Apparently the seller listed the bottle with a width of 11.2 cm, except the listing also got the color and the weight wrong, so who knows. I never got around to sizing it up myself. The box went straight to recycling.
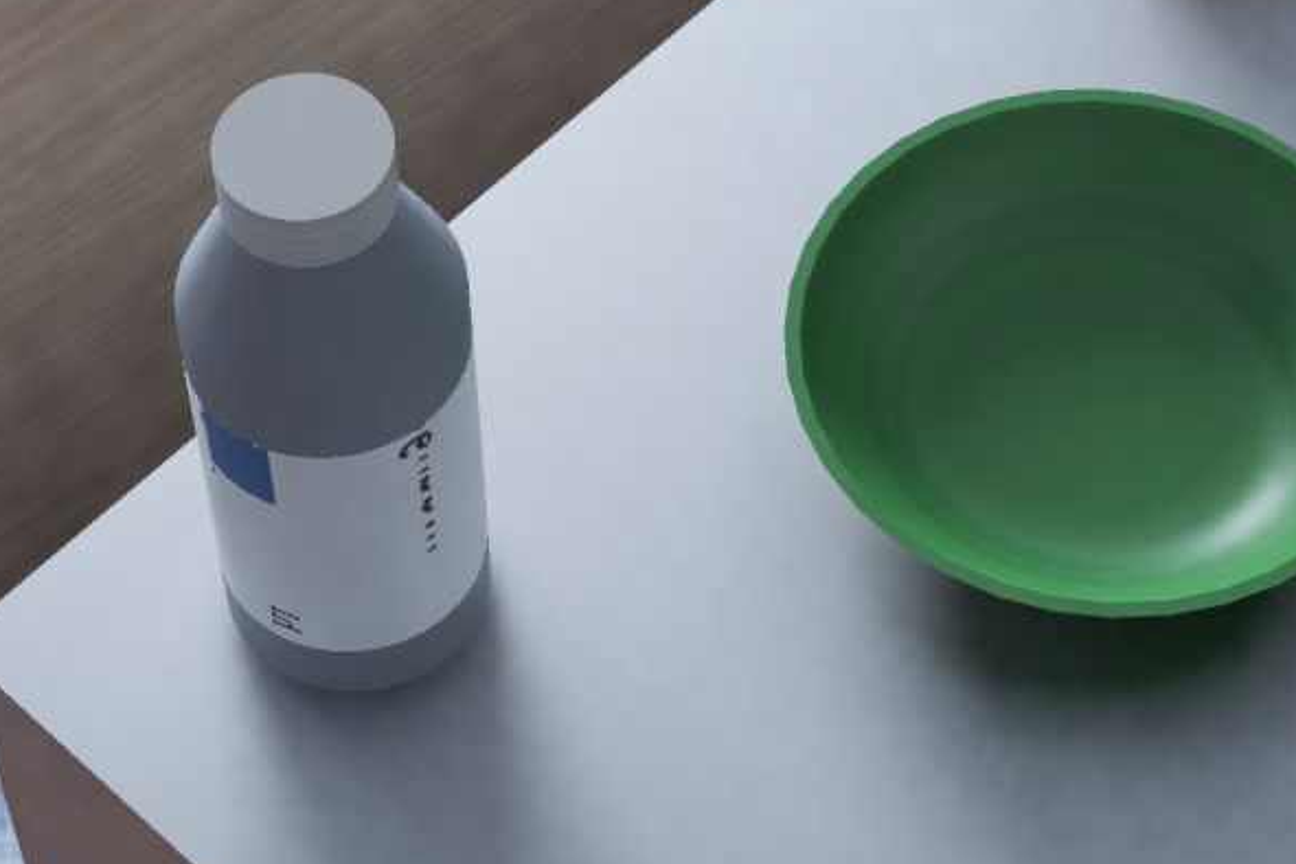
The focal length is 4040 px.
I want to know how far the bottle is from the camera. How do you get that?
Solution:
Physical span ≈ 4.9 cm
Opposite edges: (189, 397), (474, 365)
Span in pixels = √((474 - 189)² + (397 - 365)²) = 287 px
Distance = focal length · physical span / span in pixels = 4040 · 4.9 / 287 = 69.0 cm
